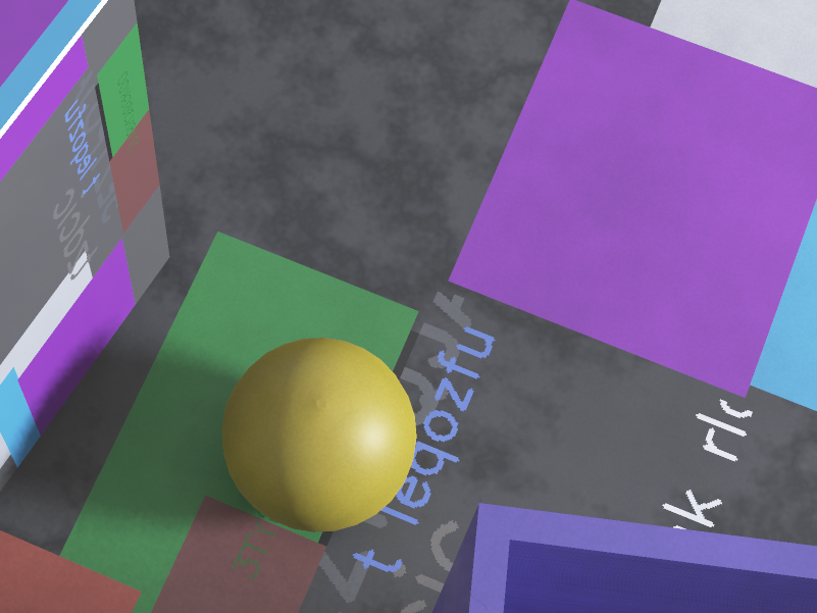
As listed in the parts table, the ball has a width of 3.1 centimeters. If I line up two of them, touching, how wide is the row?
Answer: 6.2 centimeters.
